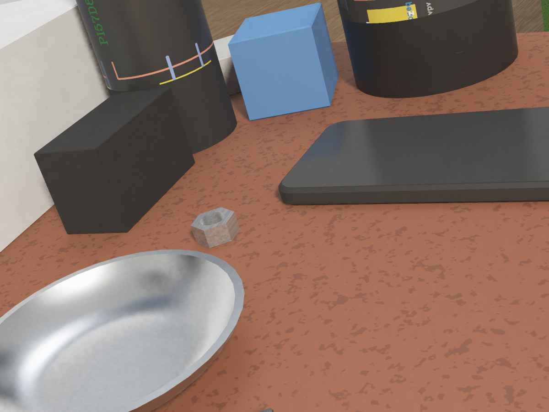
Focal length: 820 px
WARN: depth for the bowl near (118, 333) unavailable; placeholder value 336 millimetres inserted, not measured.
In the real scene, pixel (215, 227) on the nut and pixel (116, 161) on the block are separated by 61 millimetres, point to point.
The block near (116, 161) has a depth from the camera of 355 millimetres.
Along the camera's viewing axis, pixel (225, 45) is 508 millimetres out.
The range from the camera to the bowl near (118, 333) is 281 millimetres.
